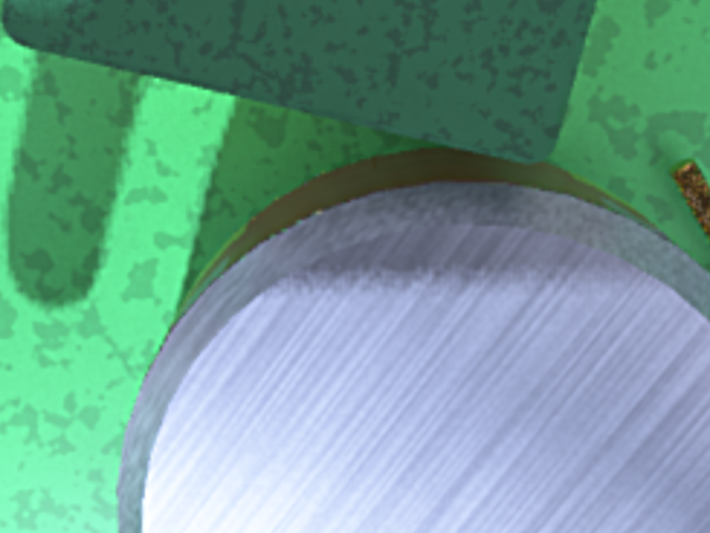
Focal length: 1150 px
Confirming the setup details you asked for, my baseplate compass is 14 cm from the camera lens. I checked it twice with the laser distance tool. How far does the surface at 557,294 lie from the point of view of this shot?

~13 cm

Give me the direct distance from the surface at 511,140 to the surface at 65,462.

~9 cm

